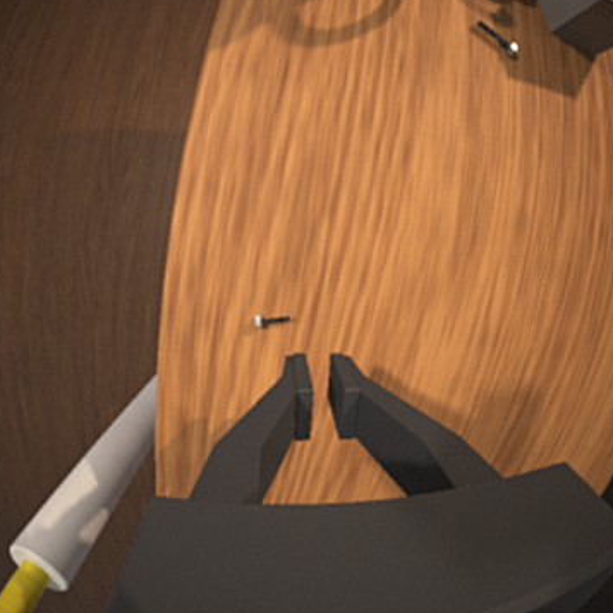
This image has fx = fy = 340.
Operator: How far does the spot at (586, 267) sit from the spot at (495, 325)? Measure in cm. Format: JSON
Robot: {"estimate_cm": 10}
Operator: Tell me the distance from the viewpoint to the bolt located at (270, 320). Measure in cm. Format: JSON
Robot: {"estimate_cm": 19.4}
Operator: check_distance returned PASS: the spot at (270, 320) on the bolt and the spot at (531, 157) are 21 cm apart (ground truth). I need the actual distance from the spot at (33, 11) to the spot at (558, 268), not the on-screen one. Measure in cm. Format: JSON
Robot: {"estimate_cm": 202.8}
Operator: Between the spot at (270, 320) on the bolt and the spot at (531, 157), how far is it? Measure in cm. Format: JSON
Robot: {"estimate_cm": 21}
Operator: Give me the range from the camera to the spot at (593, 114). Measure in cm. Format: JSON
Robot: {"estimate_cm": 17.8}
